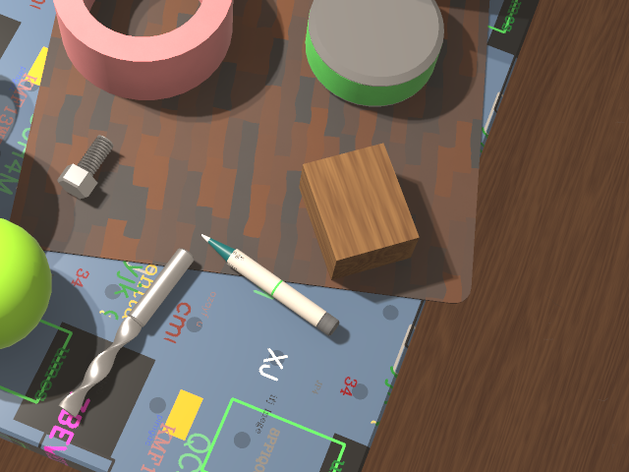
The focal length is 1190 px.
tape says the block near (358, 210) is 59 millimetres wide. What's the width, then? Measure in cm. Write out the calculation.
Actual span = 5.9 cm, as given
So the width is 5.9 cm.
